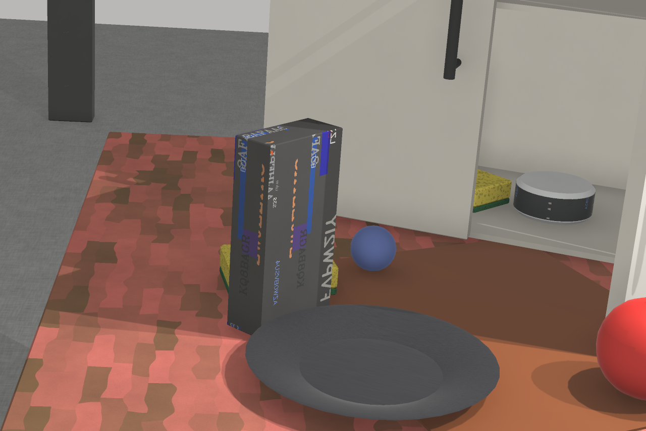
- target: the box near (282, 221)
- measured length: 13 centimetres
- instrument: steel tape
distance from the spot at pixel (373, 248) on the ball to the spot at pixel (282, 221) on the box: 14.1 centimetres.
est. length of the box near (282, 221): 13 centimetres.
